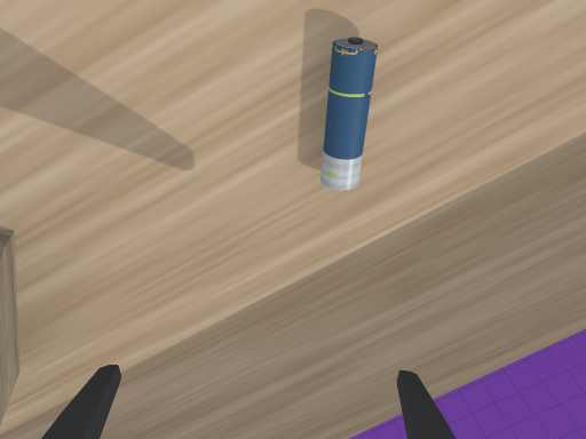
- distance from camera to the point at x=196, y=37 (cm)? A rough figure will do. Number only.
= 14
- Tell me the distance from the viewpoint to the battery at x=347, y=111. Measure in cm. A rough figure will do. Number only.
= 14
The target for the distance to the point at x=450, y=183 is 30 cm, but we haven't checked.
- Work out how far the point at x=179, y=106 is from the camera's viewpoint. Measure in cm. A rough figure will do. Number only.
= 15
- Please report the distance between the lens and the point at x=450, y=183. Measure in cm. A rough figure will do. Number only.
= 19
